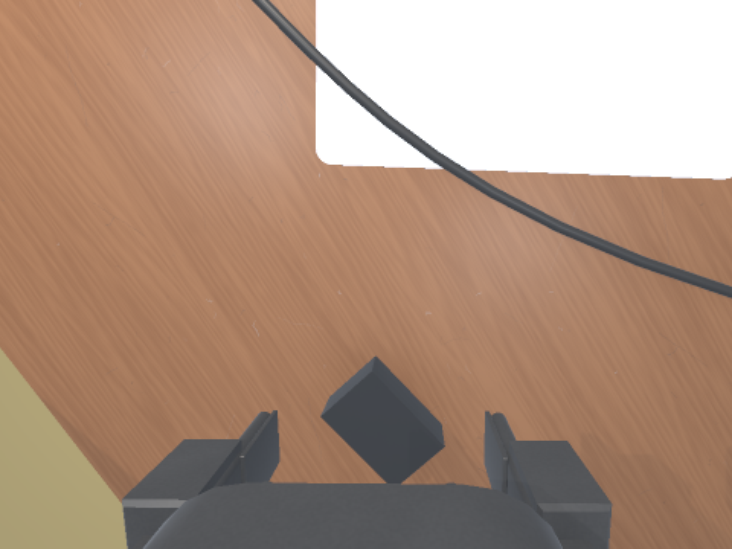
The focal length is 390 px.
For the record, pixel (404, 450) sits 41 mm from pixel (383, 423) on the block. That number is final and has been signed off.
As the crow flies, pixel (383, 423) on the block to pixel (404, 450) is 41 mm.
